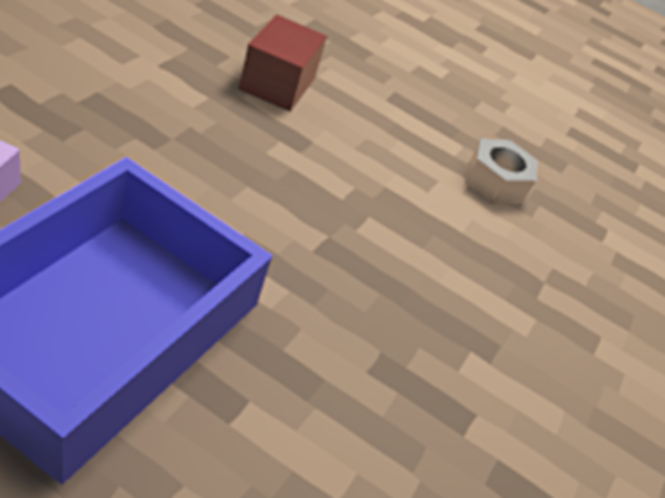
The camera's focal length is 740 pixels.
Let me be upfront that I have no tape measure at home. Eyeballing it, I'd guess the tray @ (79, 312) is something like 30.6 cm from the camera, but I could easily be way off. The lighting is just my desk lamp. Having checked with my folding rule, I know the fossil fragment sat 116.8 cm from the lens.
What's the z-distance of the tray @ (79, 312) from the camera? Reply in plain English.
32 cm or so.
